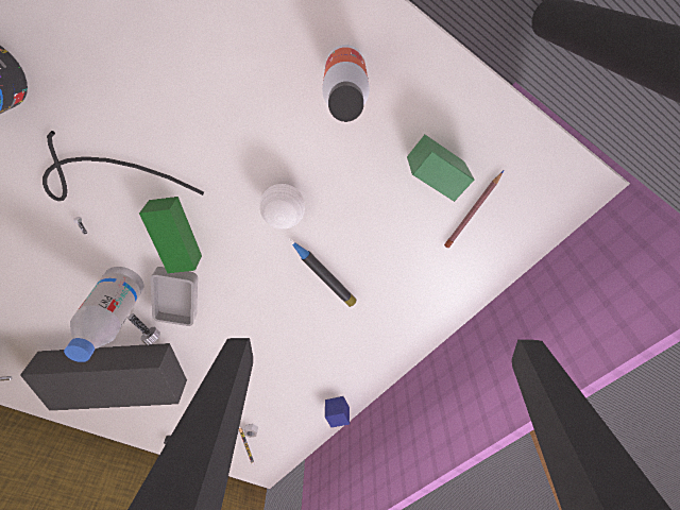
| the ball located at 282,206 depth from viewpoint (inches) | 20.1 |
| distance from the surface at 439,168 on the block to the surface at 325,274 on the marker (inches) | 9 |
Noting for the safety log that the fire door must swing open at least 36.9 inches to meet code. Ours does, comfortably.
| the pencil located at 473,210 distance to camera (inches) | 22.2 |
